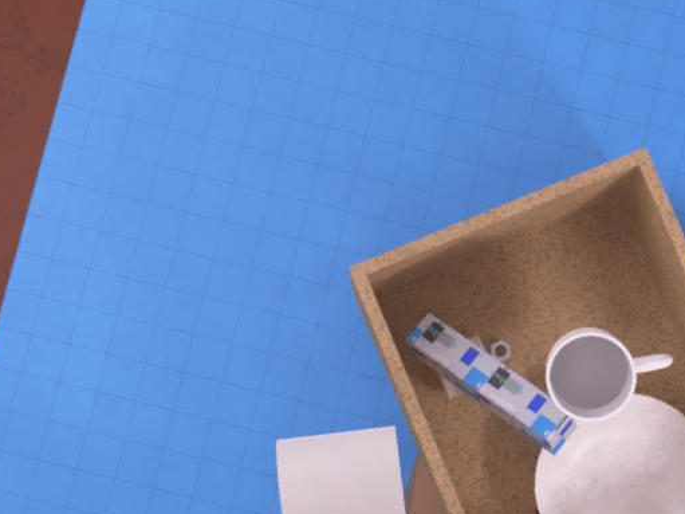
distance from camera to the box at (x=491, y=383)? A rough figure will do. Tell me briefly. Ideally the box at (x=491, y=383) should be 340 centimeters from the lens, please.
Around 172 centimeters.
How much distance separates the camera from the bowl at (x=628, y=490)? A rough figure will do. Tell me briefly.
180 centimeters from the camera.
